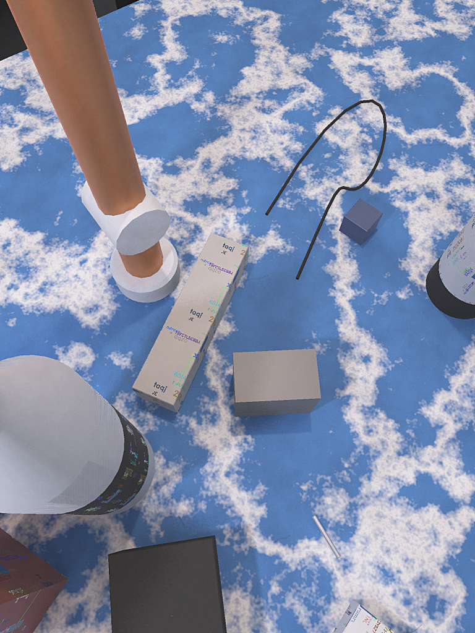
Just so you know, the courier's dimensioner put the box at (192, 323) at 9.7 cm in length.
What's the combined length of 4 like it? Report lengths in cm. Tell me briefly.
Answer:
That comes to 38.8 cm.
